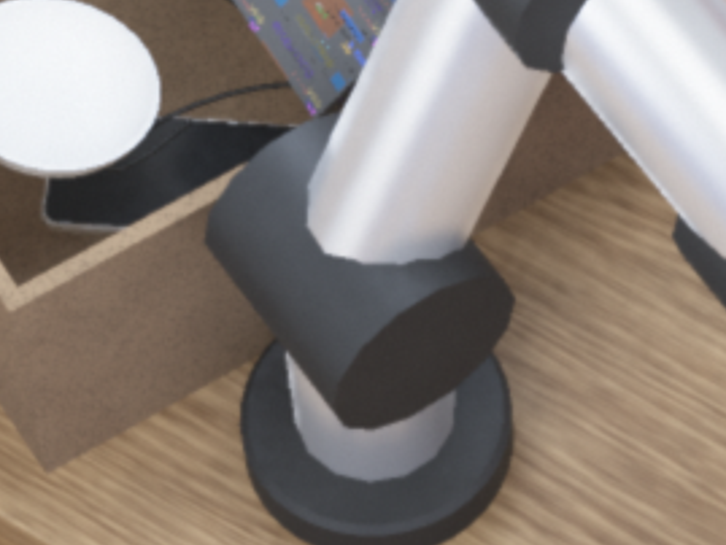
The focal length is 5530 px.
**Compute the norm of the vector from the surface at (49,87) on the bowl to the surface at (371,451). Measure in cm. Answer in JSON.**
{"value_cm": 28}

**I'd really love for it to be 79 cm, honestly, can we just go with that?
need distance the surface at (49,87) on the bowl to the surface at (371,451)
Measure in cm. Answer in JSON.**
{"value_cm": 28}

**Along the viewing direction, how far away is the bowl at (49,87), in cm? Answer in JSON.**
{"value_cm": 290}

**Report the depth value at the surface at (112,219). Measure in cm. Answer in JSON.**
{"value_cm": 292}

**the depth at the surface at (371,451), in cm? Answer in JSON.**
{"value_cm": 278}

